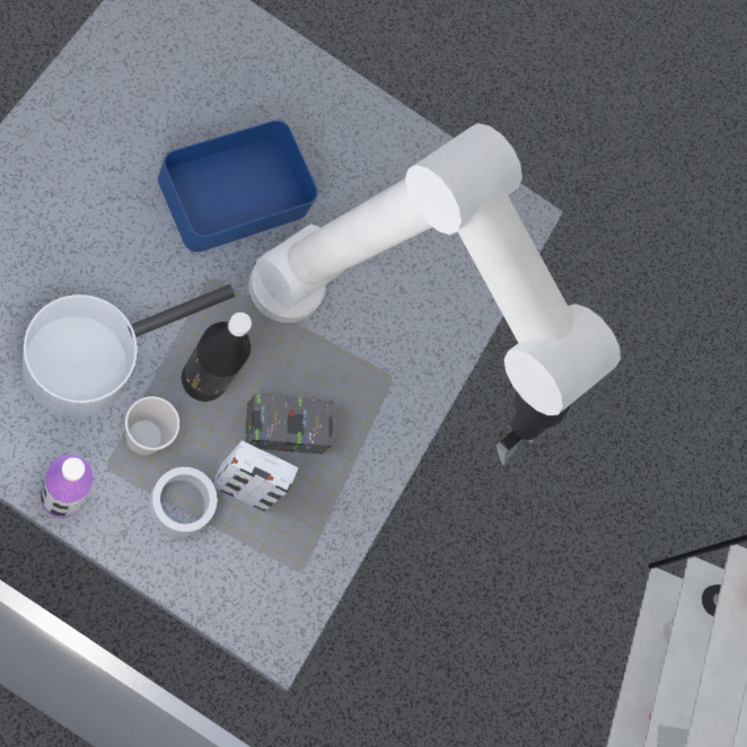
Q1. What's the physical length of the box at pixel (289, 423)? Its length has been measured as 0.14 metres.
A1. 0.14 metres

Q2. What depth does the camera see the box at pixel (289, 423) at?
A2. 2.22 metres

